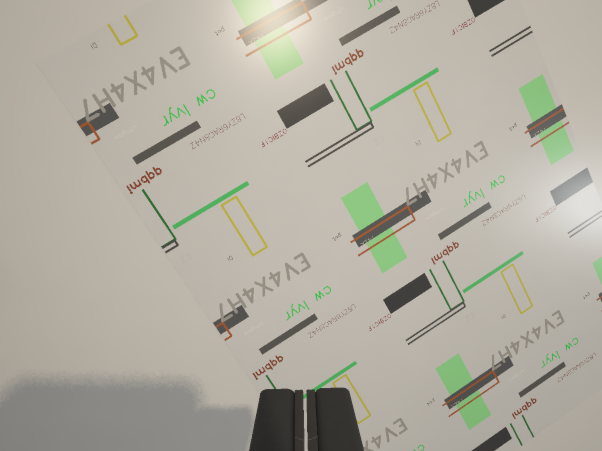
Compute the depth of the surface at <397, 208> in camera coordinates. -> Around 20.9 cm.
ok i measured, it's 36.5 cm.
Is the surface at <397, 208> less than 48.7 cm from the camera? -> yes
